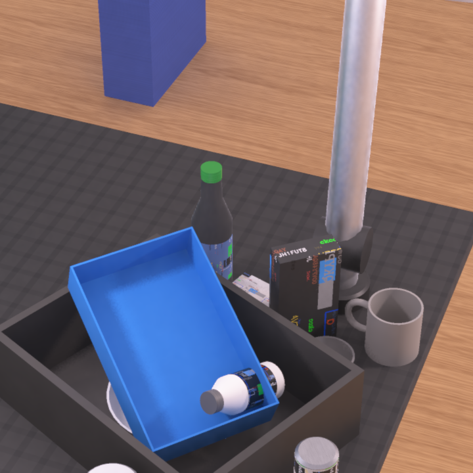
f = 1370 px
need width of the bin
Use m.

~0.19 m

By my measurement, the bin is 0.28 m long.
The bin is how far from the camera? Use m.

~1.78 m

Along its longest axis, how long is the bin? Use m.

0.28 m

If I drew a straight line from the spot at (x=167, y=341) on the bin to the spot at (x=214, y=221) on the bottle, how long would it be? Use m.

~0.22 m

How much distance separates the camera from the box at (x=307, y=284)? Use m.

~1.88 m

